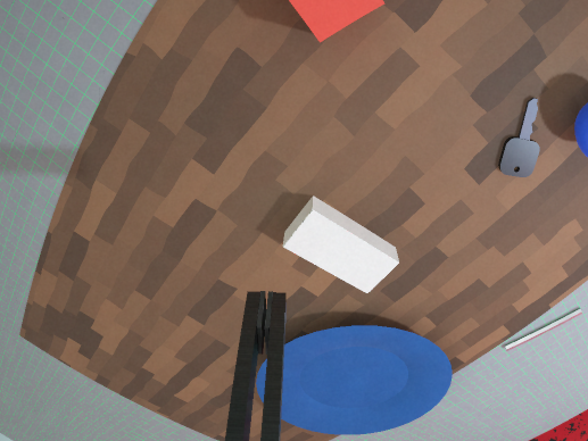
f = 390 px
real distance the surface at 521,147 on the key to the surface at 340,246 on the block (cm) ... 12.6
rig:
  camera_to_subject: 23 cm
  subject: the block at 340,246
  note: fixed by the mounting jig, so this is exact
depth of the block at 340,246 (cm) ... 23
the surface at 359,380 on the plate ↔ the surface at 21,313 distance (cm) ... 33.4
